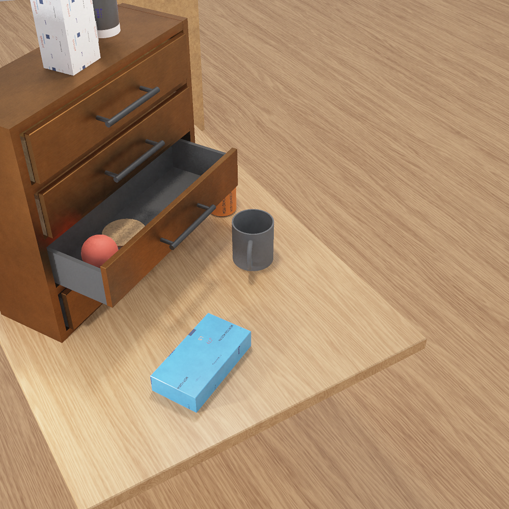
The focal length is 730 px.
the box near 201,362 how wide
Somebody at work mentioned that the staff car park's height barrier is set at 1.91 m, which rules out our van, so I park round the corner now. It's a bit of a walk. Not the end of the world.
Maybe 0.1 m.
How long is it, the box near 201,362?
0.19 m or so.
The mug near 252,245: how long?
About 0.13 m, I think.
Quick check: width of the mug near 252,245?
That'd be about 0.08 m.
